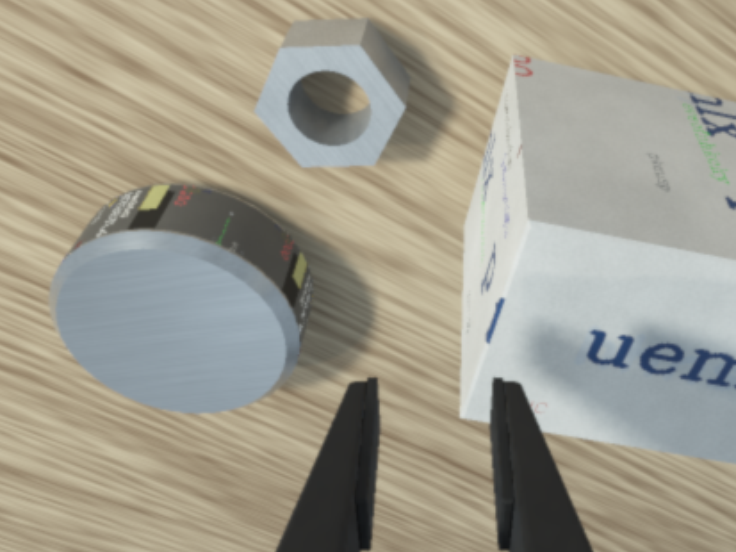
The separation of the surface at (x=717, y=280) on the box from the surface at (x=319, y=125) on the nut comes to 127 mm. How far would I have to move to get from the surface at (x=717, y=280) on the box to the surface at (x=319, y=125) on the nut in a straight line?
127 mm
